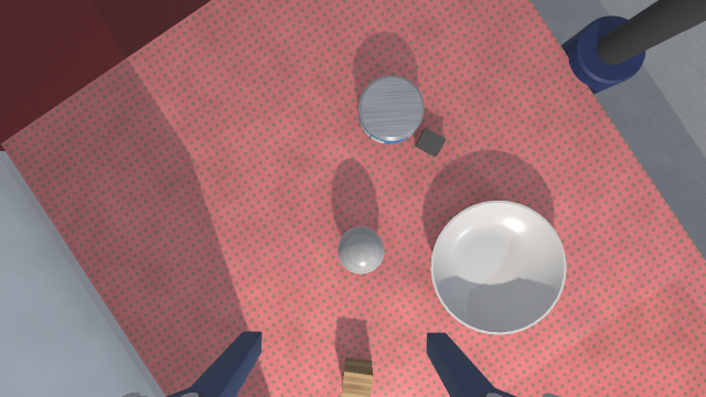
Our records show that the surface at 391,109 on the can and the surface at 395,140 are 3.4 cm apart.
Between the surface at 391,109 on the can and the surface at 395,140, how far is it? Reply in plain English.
According to the information above, 3.4 cm.

